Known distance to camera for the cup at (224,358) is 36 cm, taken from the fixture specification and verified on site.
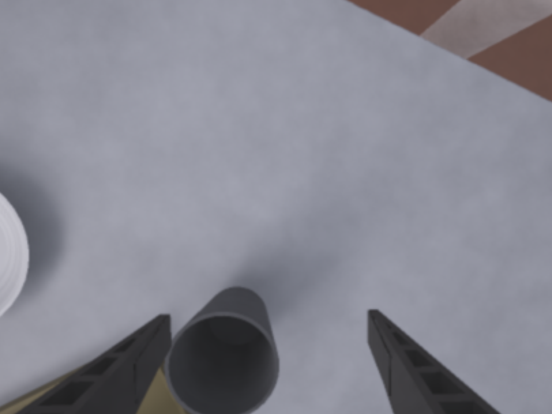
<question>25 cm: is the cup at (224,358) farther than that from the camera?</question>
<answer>yes</answer>
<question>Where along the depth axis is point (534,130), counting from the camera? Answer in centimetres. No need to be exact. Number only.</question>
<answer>35</answer>
